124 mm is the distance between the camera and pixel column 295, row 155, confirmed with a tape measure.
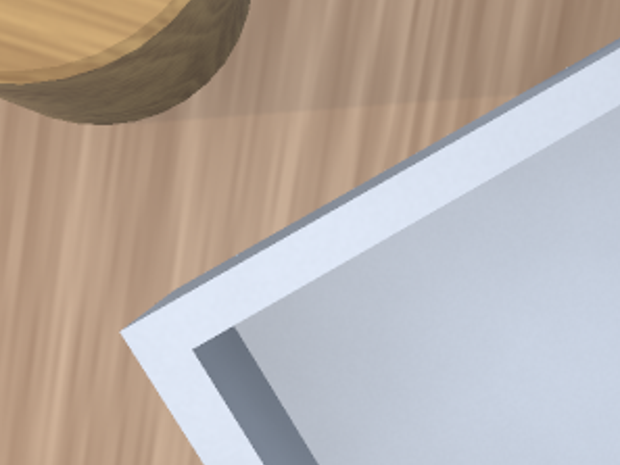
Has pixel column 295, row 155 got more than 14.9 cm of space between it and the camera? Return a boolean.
False

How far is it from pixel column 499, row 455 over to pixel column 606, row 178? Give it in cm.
4.1 cm

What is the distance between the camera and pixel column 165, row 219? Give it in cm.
12.4 cm

